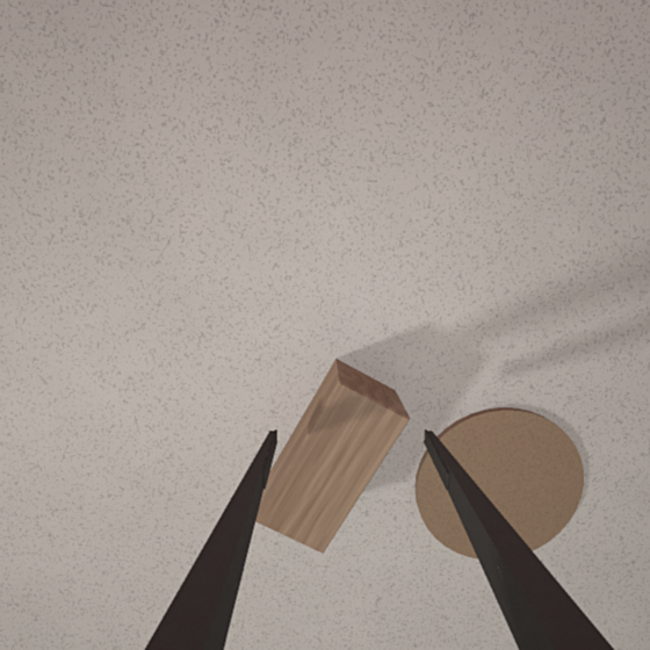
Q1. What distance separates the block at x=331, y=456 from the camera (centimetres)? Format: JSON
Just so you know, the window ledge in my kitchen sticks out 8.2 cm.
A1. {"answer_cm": 17.3}

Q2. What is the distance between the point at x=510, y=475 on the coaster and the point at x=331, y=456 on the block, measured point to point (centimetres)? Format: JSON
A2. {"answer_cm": 11.4}

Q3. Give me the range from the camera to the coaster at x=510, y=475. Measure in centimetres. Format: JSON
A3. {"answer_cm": 21.3}

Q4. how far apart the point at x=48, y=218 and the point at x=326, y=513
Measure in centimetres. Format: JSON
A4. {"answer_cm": 20.3}

